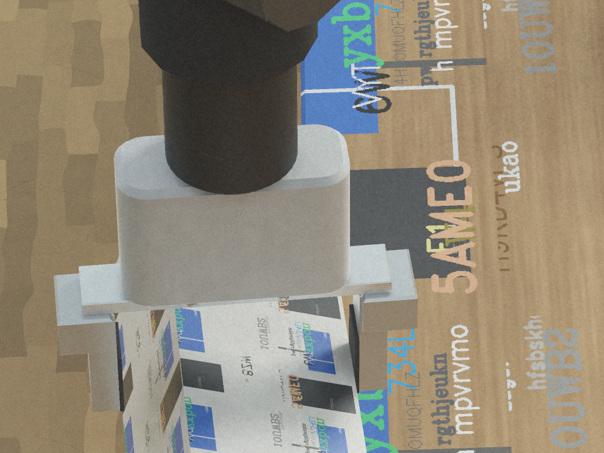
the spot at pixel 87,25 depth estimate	270 cm
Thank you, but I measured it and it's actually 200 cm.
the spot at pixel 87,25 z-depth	200 cm
